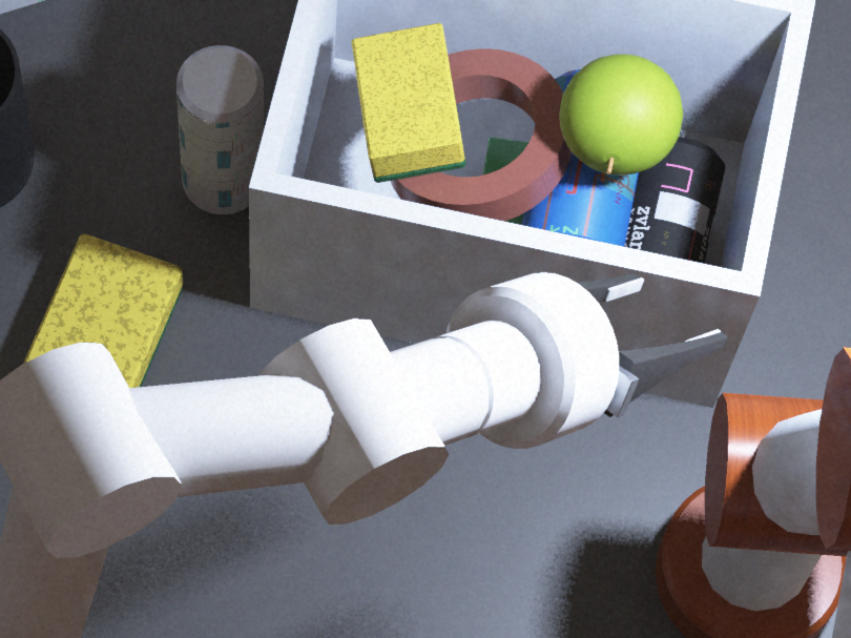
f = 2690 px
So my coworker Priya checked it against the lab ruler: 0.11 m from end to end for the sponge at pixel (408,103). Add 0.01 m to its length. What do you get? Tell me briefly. That would be 0.12 m.
